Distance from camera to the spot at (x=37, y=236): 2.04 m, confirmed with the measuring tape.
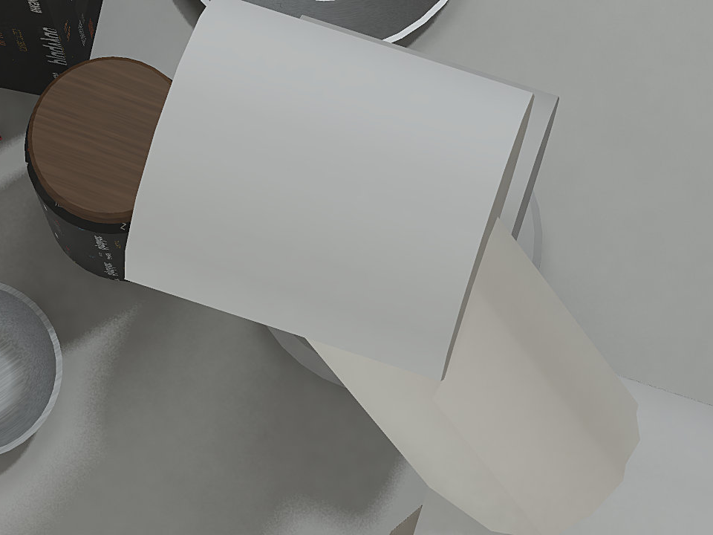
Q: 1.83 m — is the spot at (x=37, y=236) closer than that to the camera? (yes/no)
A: no
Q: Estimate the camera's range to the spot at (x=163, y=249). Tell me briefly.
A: The depth of the spot at (x=163, y=249) is 1.46 m.
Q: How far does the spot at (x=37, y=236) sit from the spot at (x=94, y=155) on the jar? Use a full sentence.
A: Between the spot at (x=94, y=155) on the jar and the spot at (x=37, y=236), the distance is 0.16 m.
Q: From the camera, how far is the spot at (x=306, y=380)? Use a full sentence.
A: Along the camera's viewing axis, the spot at (x=306, y=380) is 2.02 m out.
